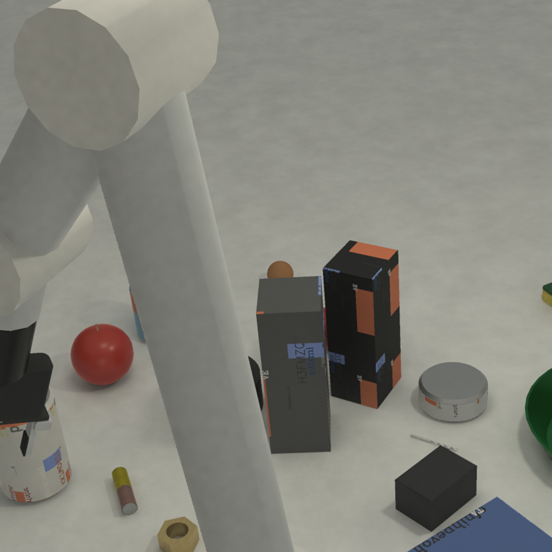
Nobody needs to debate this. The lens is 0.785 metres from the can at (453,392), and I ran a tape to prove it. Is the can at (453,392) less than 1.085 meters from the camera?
Yes

